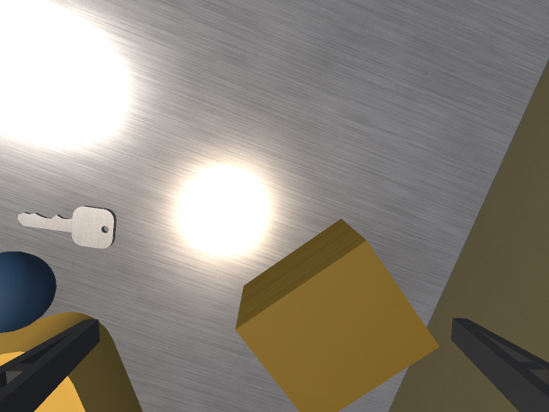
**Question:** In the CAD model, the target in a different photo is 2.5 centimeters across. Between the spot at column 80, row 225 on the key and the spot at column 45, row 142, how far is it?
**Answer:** 4.7 centimeters

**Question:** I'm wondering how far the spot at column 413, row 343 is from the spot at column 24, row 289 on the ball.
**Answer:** 18 centimeters

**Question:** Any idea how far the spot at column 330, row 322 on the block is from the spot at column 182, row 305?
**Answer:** 9.2 centimeters

